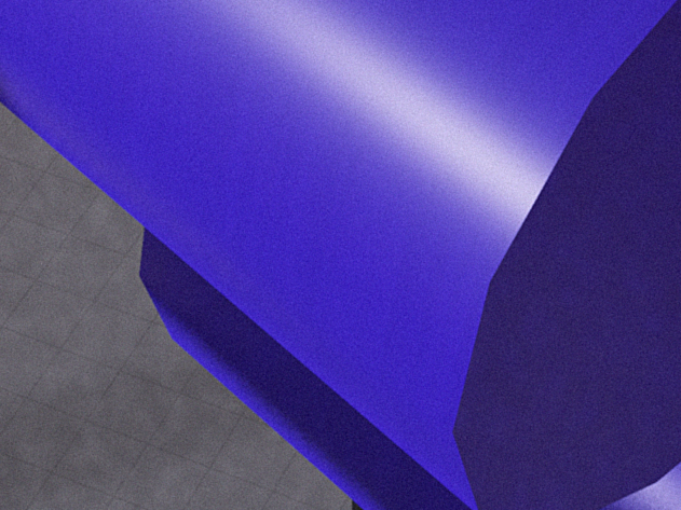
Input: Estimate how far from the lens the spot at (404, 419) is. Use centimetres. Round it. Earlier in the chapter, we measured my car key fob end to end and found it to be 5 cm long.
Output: 23 cm.
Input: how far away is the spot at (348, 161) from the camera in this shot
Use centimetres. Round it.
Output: 22 cm.
